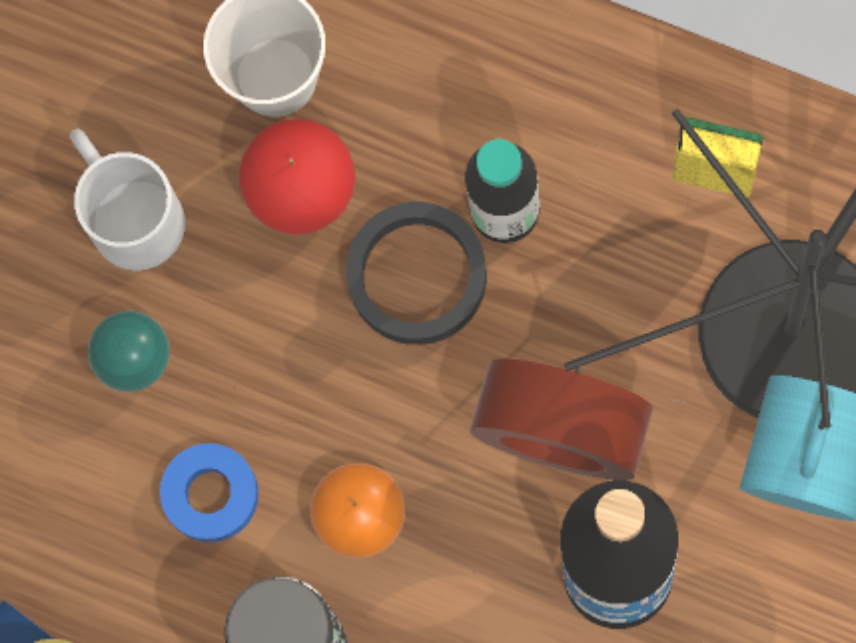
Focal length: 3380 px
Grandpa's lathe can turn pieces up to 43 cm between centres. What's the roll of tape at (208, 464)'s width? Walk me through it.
Distance ≈ 234.5 cm
Edge pixels: (174, 458), (242, 526)
Span in pixels = √((242 - 174)² + (526 - 458)²) = 96 px
Physical span = distance · span in pixels / focal length = 234.5 · 96 / 3380 = 6.7 cm
